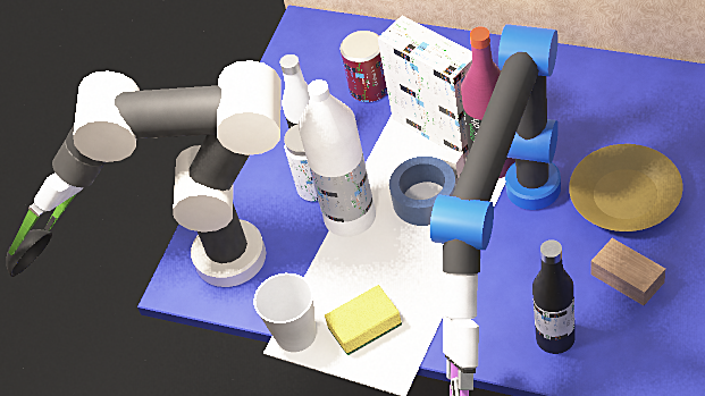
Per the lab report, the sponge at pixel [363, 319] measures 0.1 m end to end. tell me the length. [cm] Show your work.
Actual size ~ 10.0 cm (given)
No estimate is needed, so the answer is 10.0 cm.
